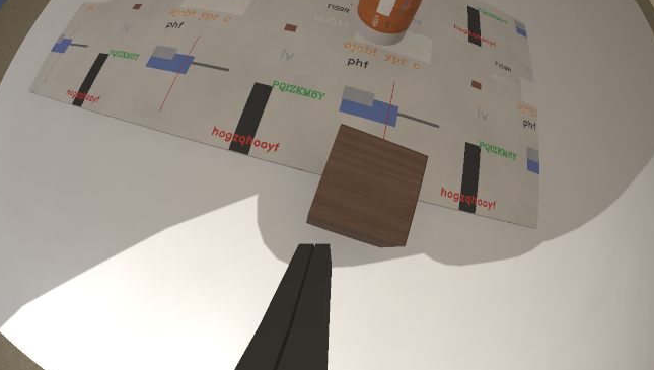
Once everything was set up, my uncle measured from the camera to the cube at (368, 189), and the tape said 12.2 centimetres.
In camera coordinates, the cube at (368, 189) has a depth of 12.2 centimetres.
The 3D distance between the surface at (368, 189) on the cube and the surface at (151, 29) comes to 20.1 centimetres.
